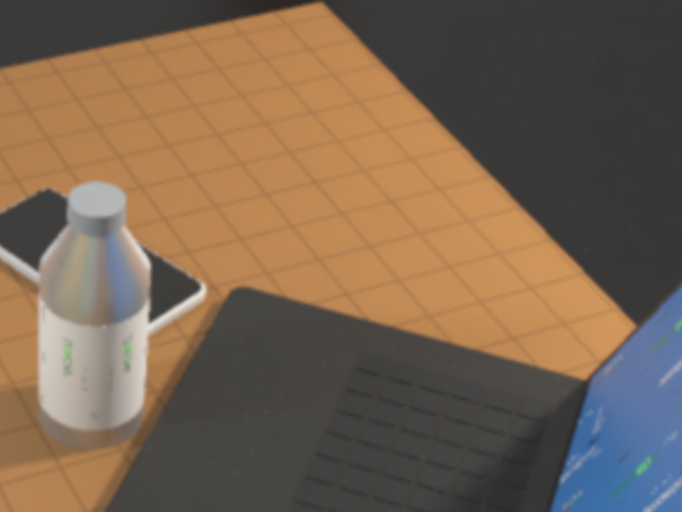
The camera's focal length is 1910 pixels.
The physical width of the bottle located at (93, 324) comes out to 0.057 m.
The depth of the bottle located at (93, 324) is 0.998 m.
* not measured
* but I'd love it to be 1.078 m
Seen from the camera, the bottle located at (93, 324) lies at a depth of 0.998 m.
